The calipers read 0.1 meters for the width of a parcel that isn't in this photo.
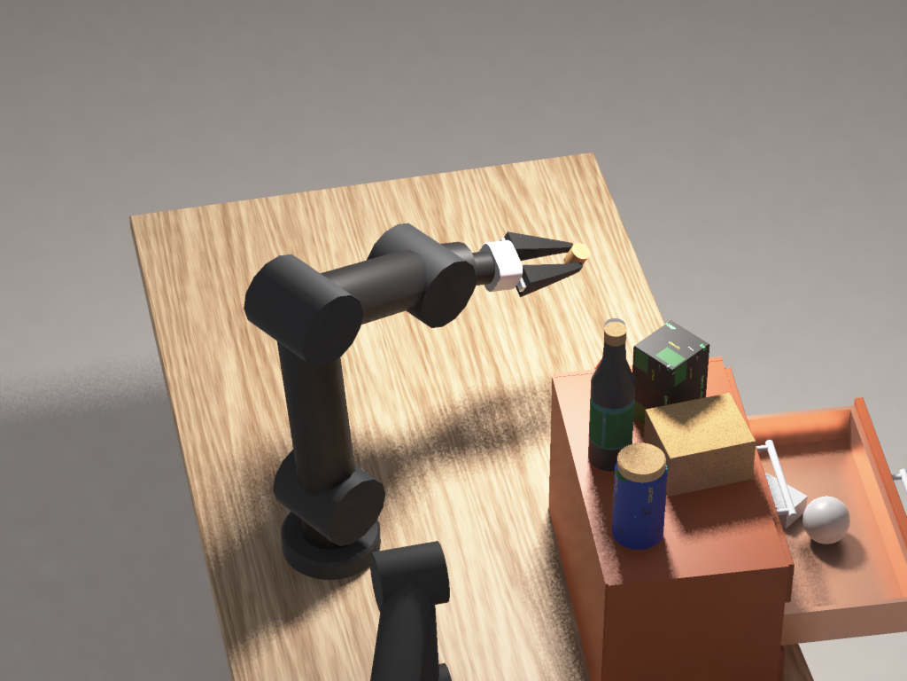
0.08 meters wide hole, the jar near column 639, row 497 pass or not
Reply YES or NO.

YES

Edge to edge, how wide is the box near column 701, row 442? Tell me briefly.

0.13 meters, roughly.

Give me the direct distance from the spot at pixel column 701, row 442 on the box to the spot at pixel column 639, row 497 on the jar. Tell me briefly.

About 0.17 meters, straight-line.

